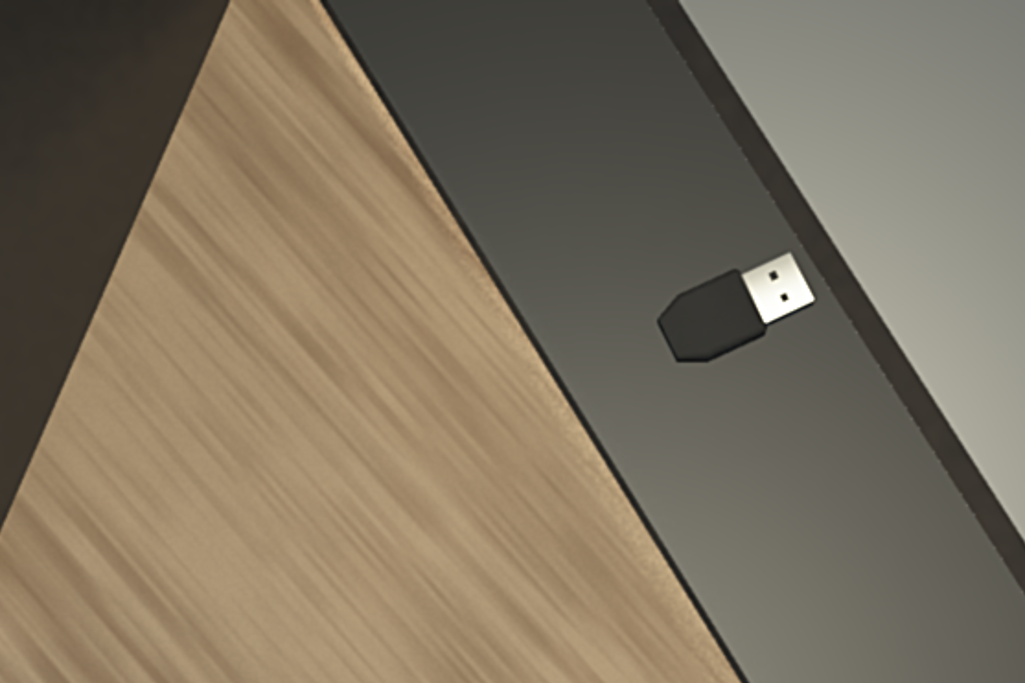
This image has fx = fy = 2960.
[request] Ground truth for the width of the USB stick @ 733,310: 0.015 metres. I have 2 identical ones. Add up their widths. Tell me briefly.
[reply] That would be 0.03 metres.
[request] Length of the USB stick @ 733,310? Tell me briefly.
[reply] It's 0.031 metres long.
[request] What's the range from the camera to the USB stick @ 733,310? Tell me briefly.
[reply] The camera is 0.613 metres from the USB stick @ 733,310.
